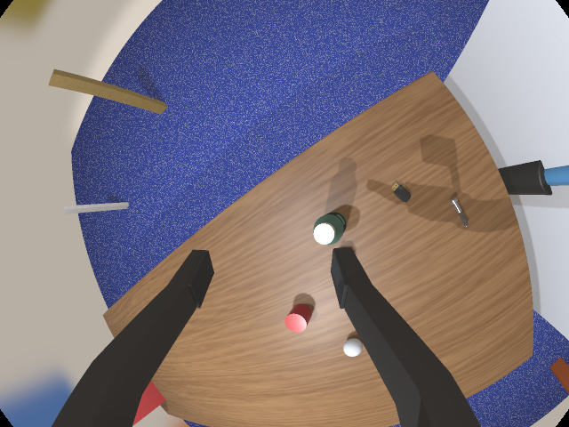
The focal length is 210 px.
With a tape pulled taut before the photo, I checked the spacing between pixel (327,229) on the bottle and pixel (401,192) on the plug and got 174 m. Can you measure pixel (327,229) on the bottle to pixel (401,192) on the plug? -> 174 m can't be right. It looks like about 174 mm.
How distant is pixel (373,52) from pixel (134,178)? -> about 2628 mm
